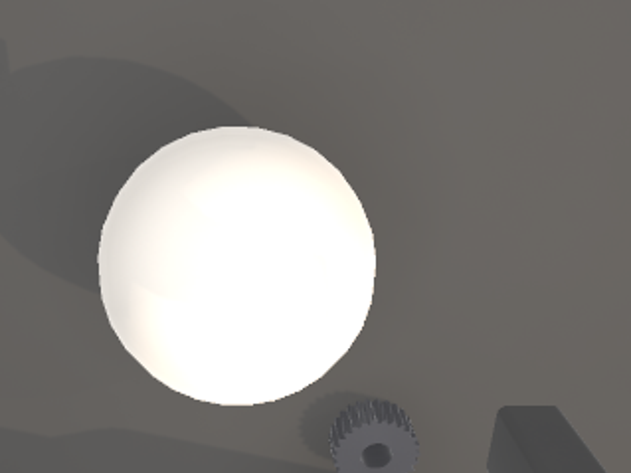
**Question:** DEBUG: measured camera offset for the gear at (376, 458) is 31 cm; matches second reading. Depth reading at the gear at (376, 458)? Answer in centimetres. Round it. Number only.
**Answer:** 31

